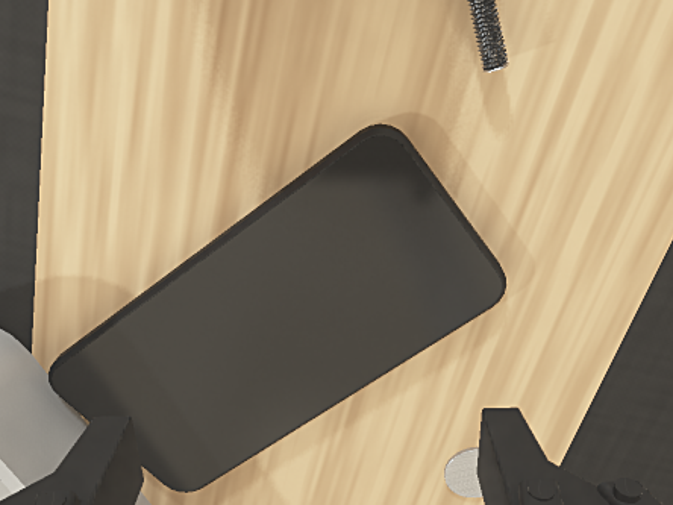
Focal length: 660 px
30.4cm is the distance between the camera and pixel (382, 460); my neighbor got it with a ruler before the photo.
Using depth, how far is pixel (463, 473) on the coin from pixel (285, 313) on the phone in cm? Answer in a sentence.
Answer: Pixel (463, 473) on the coin and pixel (285, 313) on the phone are 11.9cm apart.
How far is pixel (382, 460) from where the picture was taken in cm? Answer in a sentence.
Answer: The z-distance from the camera to pixel (382, 460) is 30.4cm.
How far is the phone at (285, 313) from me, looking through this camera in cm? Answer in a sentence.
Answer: The camera sees the phone at (285, 313) at a depth of 26.2cm.
